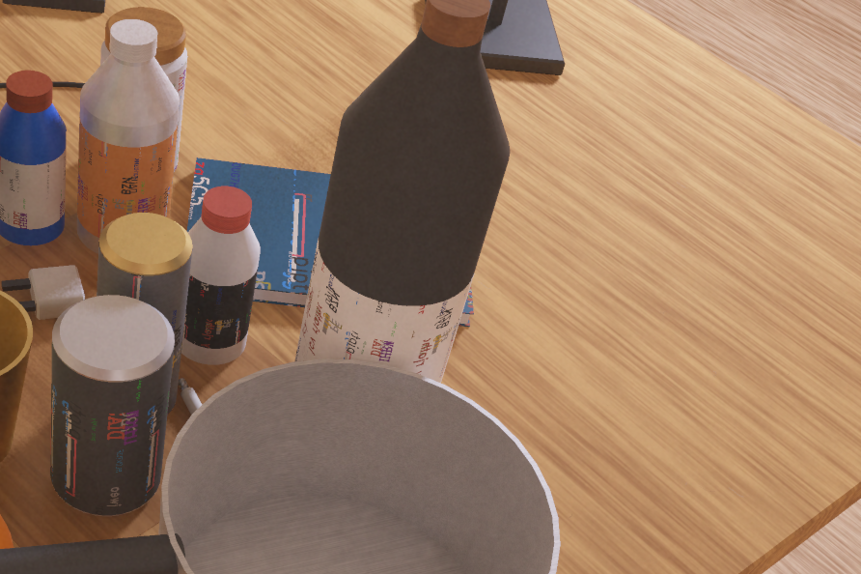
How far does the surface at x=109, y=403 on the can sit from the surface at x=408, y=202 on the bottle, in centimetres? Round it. 19 cm
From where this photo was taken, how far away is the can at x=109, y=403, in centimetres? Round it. About 73 cm from the camera.
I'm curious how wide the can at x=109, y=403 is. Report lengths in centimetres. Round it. The can at x=109, y=403: about 6 cm.
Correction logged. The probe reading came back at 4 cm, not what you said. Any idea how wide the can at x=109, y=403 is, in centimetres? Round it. 4 cm
